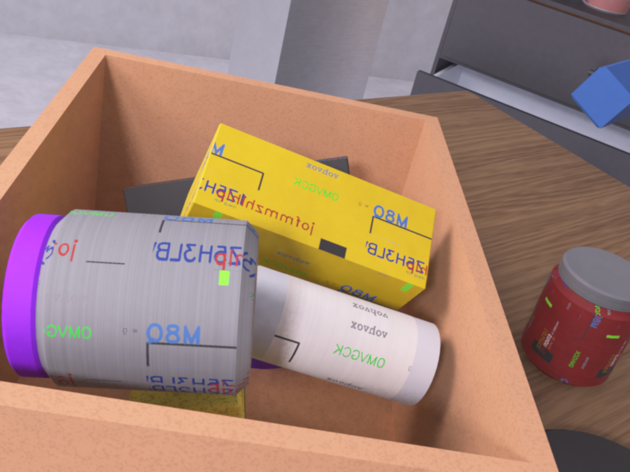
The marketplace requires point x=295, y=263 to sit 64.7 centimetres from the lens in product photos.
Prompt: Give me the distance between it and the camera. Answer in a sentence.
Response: In camera coordinates, point x=295, y=263 has a depth of 47.7 centimetres.

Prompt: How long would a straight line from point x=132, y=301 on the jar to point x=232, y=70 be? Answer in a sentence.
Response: Between point x=132, y=301 on the jar and point x=232, y=70, the distance is 164 centimetres.

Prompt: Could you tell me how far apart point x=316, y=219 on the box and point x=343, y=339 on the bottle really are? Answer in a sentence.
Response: From point x=316, y=219 on the box to point x=343, y=339 on the bottle it is 8 centimetres.

